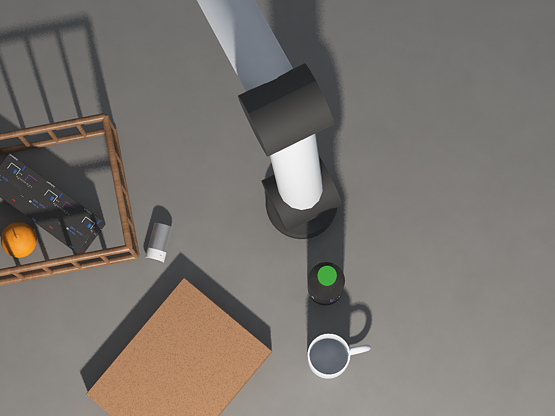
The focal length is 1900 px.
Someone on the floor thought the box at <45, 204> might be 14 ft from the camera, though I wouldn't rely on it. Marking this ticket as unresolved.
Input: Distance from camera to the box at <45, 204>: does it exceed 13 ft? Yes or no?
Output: no
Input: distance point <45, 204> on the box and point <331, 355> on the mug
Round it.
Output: around 2 ft
